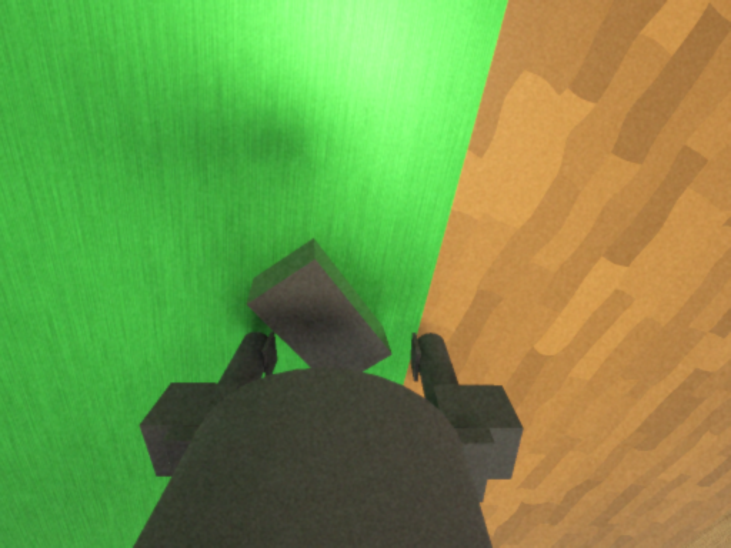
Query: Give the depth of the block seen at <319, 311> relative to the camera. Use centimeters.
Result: About 13.7 cm.
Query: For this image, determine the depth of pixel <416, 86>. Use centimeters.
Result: About 12.4 cm.
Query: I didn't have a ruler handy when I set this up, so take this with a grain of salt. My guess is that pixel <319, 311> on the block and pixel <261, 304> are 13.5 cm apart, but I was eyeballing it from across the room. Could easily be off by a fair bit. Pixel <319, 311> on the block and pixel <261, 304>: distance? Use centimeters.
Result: About 2.1 cm.
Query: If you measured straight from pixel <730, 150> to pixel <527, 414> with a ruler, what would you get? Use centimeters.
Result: About 16.6 cm.
